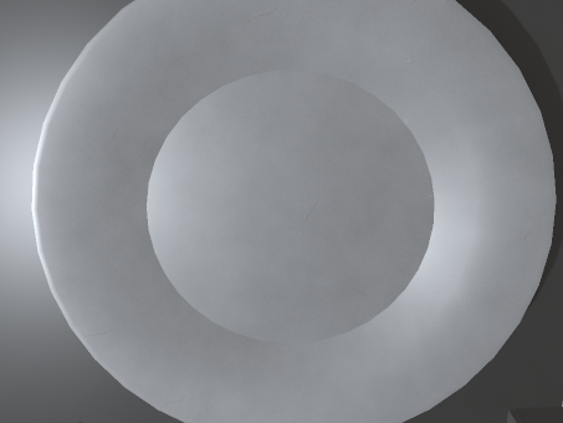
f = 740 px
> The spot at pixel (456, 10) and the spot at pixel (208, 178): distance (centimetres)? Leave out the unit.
13.4
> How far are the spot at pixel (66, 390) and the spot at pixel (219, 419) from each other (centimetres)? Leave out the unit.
8.8
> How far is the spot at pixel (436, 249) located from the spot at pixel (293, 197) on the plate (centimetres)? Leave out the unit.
7.5
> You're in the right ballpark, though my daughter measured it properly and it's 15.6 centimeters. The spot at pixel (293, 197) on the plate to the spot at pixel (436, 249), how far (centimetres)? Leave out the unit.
15.6
